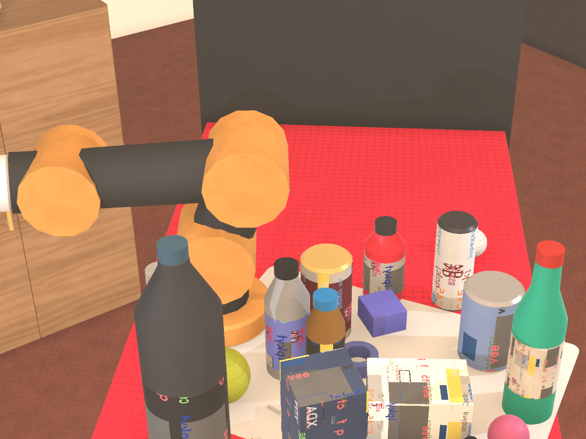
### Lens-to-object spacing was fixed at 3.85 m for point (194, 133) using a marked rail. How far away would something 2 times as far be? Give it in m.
7.7 m

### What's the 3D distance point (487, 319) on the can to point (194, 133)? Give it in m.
roughly 2.749 m

